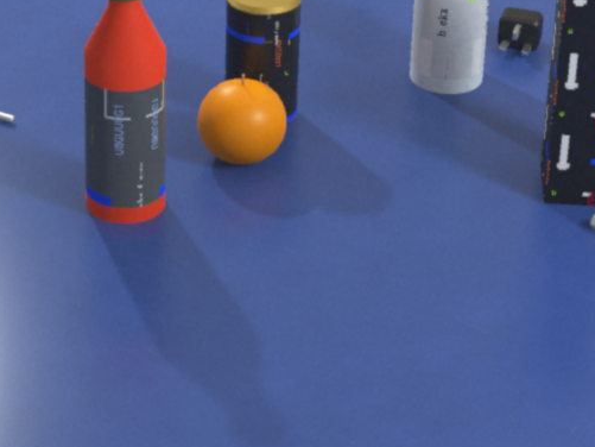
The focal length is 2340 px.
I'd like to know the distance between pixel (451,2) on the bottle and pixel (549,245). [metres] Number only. 0.29
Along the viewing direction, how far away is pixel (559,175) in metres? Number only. 1.99
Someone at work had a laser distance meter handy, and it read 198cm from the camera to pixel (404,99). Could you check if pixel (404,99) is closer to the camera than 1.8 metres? no
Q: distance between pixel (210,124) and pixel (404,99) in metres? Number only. 0.21
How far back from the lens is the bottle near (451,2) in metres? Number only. 1.95
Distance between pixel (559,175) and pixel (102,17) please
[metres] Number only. 0.38
